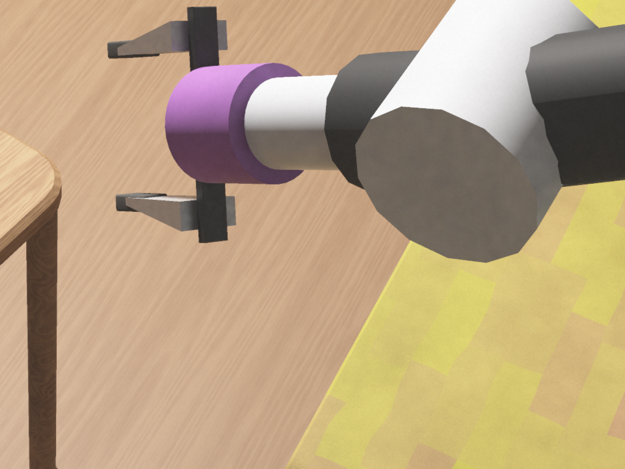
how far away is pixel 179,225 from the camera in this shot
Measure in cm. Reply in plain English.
About 91.6 centimeters.
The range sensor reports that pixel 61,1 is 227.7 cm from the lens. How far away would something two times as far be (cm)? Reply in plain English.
That comes to 455.4 centimeters.
